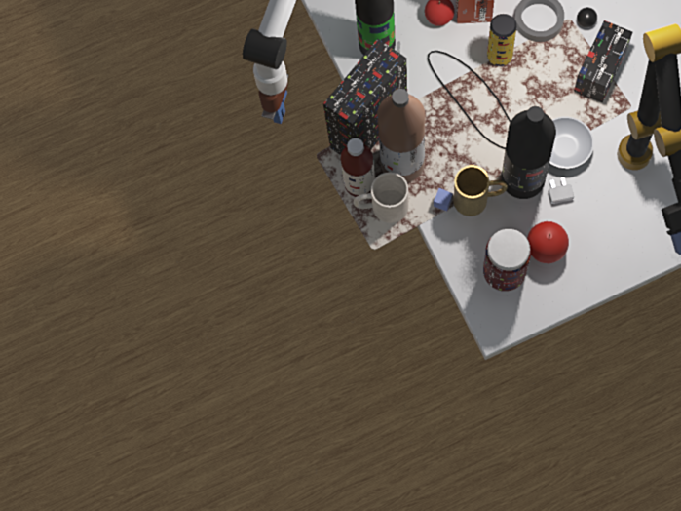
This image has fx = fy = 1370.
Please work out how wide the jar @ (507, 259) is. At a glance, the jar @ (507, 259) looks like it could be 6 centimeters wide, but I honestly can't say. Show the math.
Depth ≈ 251.6 cm
Endpoints: (485, 255), (528, 264)
Size in the image = sqrt((528 - 485)^2 + (264 - 255)^2) = 44 px
Real size = depth * size in the image / focal length = 251.6 * 44 / 1370 = 8.1 cm
